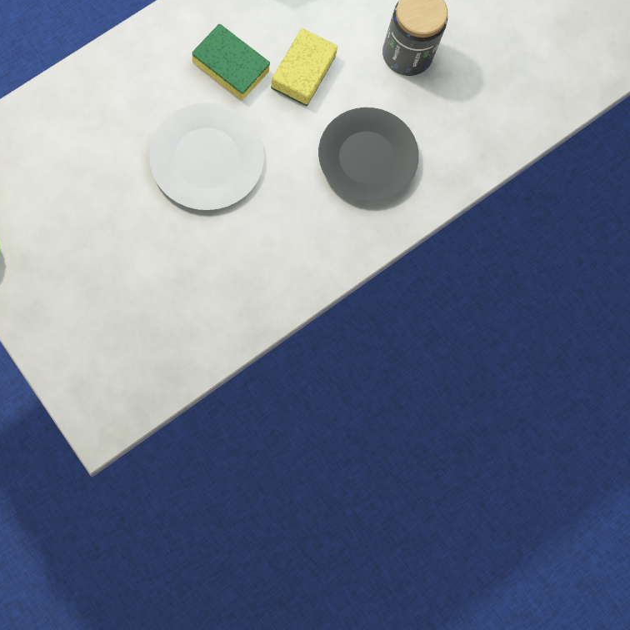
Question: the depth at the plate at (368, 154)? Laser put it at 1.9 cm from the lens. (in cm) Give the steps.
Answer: 1.9 cm can't be right, so I'll go by the picture.
Real size: about 15.5 cm
Opposite edges: (318, 154), (418, 154)
Apparent size = 418 - 318 = 100 px
Focal length: about 1220 px
Depth = focal length * real size / apparent size = 1220 * 15.5 / 100 = 189.1 cm
